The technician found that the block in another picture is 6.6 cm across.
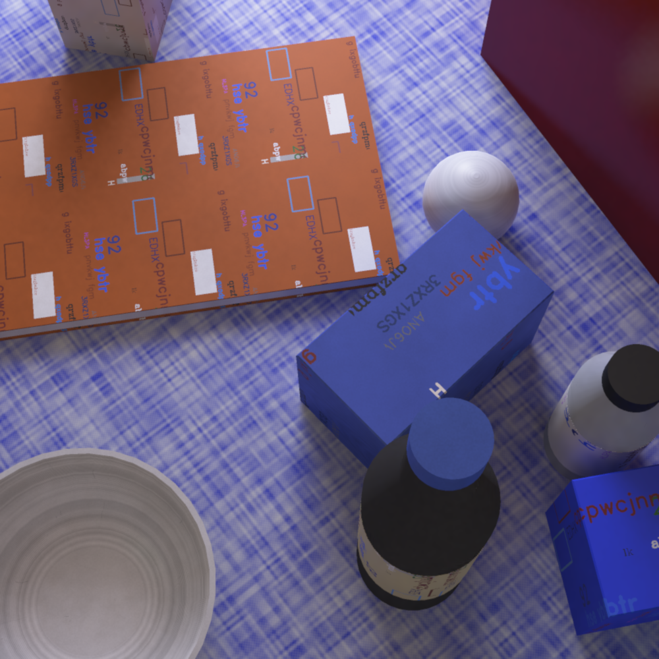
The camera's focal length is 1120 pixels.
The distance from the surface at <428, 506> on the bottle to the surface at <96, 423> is 26.9 cm.
